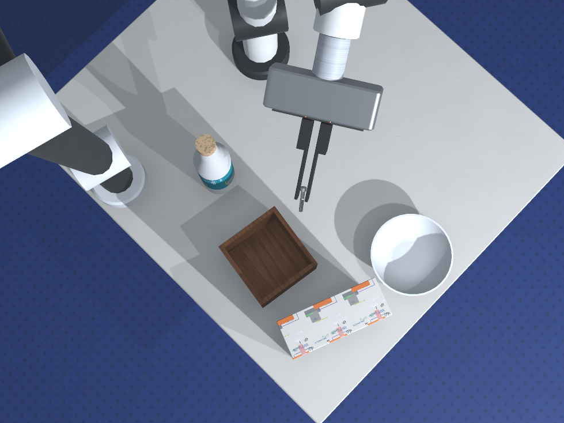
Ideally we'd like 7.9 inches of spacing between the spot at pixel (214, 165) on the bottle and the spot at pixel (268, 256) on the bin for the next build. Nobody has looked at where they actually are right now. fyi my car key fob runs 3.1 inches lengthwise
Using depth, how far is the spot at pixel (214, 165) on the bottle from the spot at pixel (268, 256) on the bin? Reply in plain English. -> approx 8.8 inches
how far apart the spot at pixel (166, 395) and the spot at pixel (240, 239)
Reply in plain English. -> It's about 30.8 inches.
